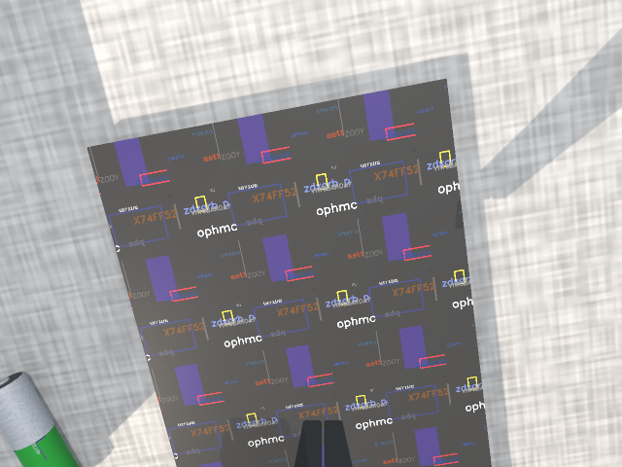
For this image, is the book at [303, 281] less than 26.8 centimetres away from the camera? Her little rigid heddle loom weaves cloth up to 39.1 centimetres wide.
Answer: Yes
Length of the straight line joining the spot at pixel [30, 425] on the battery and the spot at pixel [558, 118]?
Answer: 30.4 centimetres
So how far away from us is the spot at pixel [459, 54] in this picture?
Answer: 20.9 centimetres
